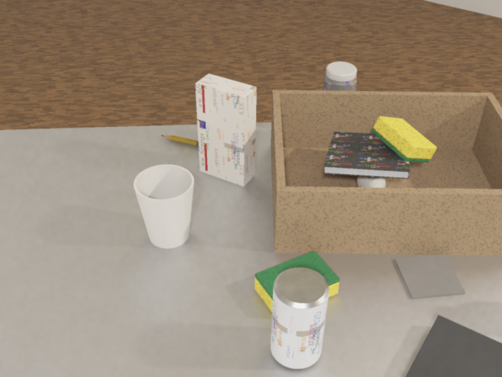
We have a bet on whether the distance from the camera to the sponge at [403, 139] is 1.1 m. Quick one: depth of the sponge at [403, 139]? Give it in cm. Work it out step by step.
Actual size: about 10.7 cm
Edge pixels: (378, 118), (428, 160)
Size in pixels = sqrt((428 - 378)^2 + (160 - 118)^2) = 65 px
Focal length: about 600 px
Distance = focal length * actual size / size in pixels = 600 * 10.7 / 65 = 98.8 cm
